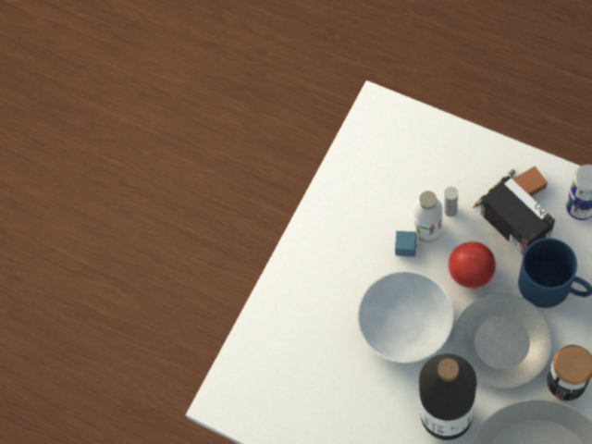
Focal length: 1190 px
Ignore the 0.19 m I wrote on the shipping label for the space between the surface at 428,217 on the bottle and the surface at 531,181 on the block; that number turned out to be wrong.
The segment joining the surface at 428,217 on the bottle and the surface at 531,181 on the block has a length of 0.23 m.
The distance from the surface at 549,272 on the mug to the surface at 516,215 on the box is 0.13 m.
